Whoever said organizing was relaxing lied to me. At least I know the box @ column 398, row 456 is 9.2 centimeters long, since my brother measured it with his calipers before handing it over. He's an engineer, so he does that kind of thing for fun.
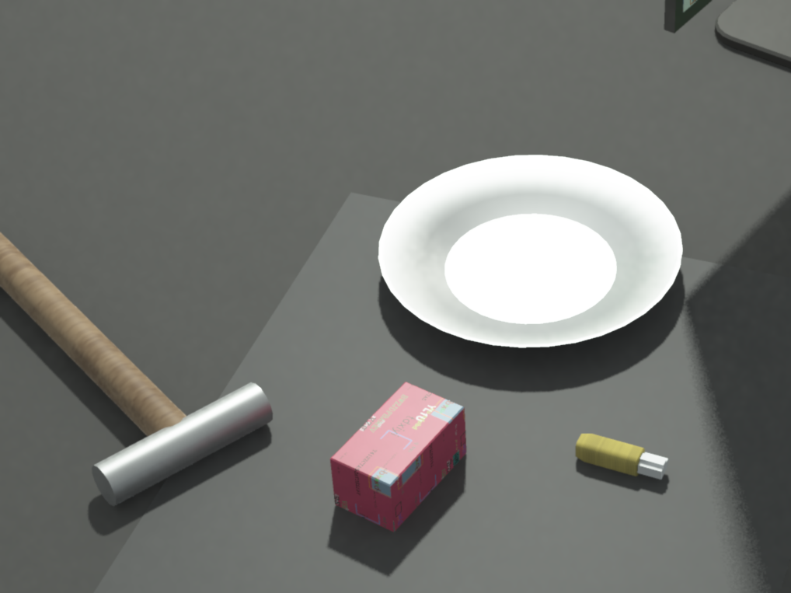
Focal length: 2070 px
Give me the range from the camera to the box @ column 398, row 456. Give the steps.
Real size = 9.2 cm (given)
Edges: (348, 510), (449, 400)
Size in pixels = √((449 - 348)² + (510 - 400)²) = 149 px
Depth = focal length · real size / size in pixels = 2070 · 9.2 / 149 = 127.8 cm
